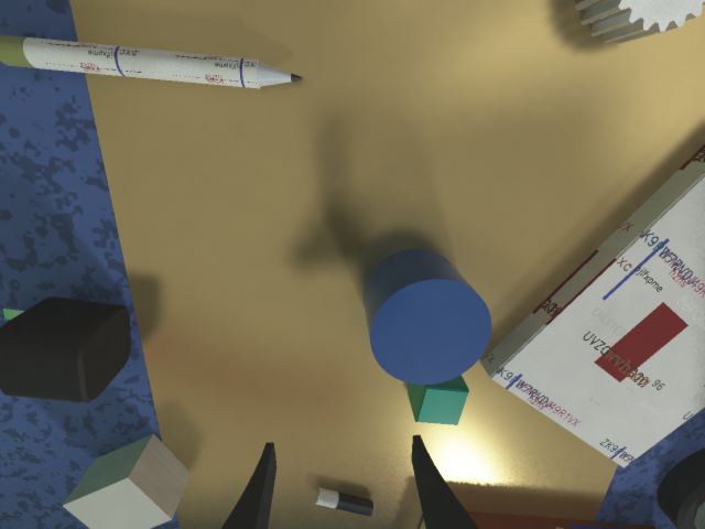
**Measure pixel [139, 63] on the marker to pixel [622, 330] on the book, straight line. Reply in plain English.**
Around 11.2 inches.

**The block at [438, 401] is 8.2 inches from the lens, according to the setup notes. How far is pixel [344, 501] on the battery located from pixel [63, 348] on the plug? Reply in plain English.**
I get 8.3 inches.

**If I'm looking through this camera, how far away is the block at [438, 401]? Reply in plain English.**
The answer is 8.2 inches.

